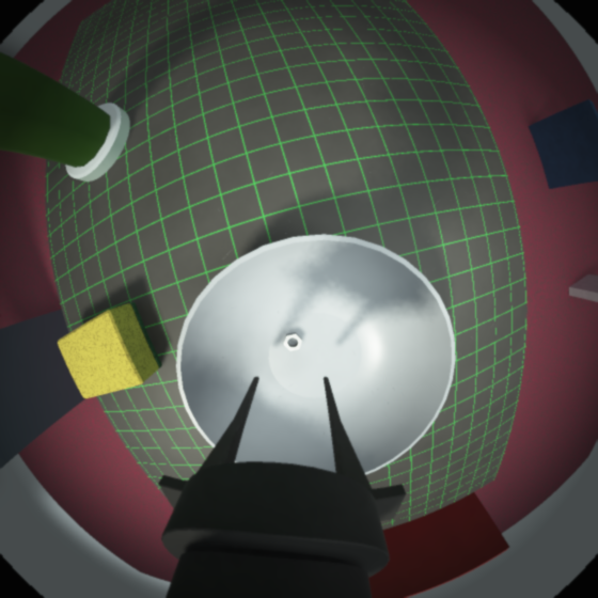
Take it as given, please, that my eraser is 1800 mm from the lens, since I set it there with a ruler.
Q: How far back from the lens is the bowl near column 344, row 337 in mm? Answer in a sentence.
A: The bowl near column 344, row 337 is at a depth of 199 mm.
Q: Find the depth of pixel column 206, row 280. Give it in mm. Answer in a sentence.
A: The range from the camera to pixel column 206, row 280 is 194 mm.
